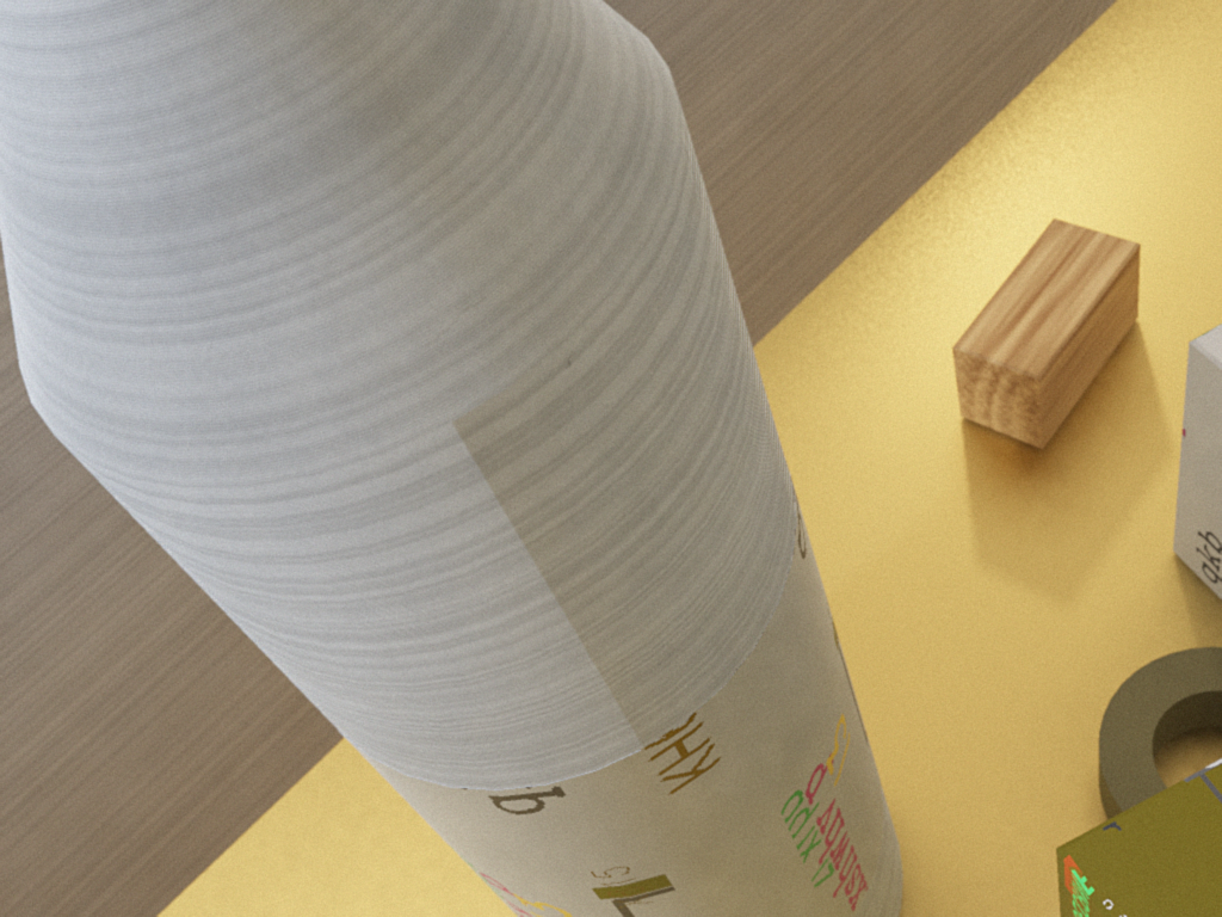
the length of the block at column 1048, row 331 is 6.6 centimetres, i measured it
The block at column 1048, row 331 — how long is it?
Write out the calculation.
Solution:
Actual size = 6.6 cm (from the question)
No estimate is needed, so the answer is 6.6 cm.
